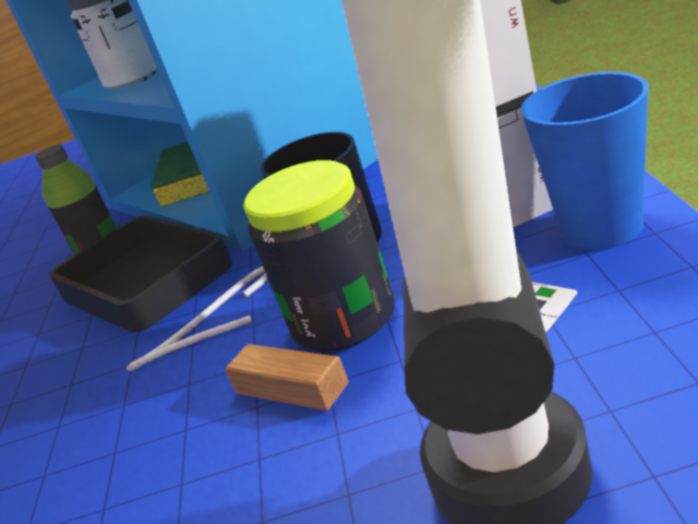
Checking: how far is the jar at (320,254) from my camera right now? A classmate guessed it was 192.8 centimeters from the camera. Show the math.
True span ≈ 14.1 cm
Opposite edges: (290, 167), (349, 346)
Apparent span = √((349 − 290)² + (346 − 167)²) = 188 px
Focal length ≈ 770 px
Depth = focal length × true span ÷ apparent span = 770 × 14.1 ÷ 188 = 57.8 cm
